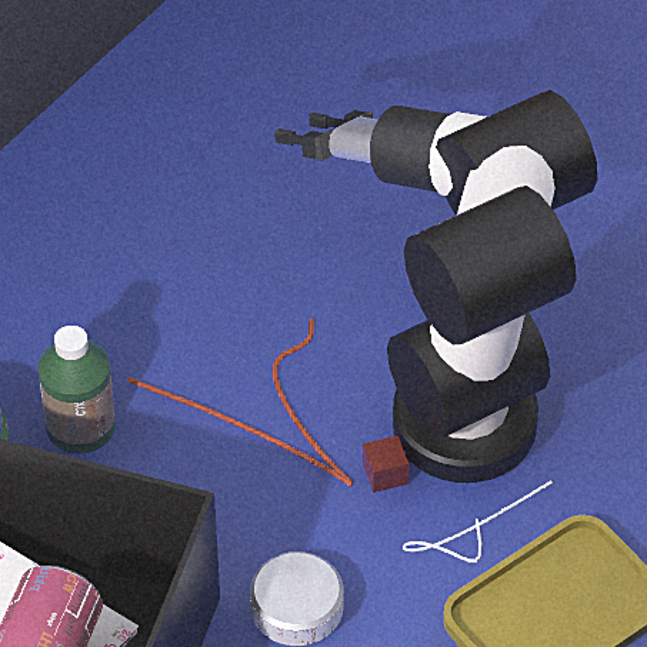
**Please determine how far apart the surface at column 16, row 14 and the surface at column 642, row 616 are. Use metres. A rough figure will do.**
0.9 metres

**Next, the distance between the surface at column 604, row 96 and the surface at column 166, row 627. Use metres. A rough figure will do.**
0.9 metres

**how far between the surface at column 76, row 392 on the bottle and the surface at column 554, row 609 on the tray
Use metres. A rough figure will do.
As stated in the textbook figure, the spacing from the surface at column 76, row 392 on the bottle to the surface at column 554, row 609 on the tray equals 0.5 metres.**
0.5 metres

